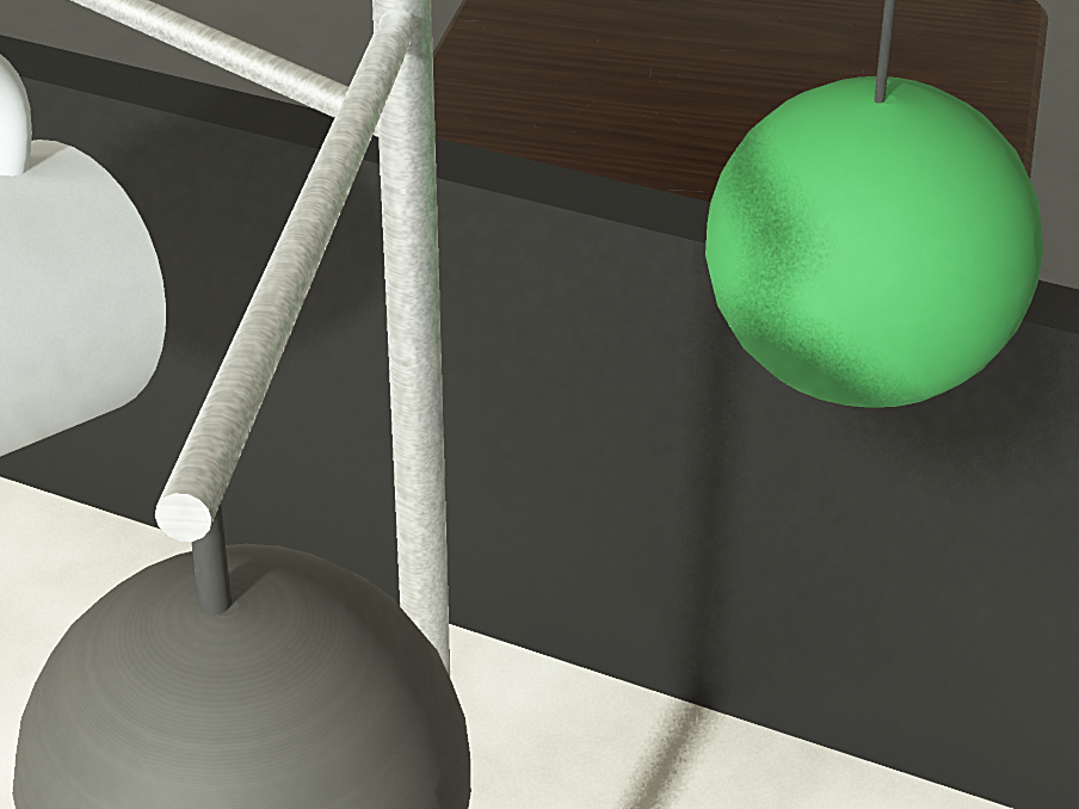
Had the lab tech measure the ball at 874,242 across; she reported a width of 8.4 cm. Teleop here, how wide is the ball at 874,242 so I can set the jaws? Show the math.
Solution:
Real span = 8.4 cm (from the question)
Answer: 8.4 cm
